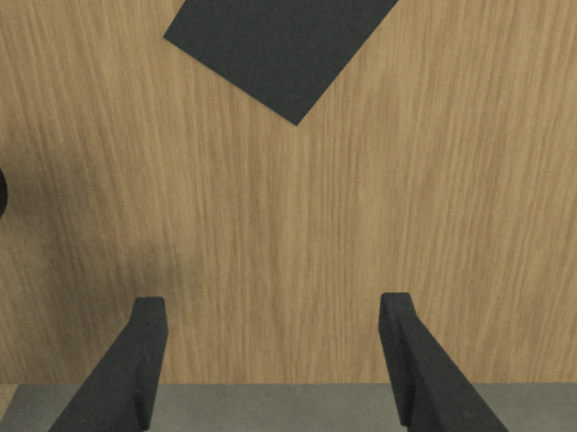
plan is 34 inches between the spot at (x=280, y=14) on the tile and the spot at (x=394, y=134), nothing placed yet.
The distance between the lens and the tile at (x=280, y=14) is 14.1 inches.
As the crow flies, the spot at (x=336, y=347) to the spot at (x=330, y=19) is 10.3 inches.
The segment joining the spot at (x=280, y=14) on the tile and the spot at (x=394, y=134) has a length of 4.1 inches.
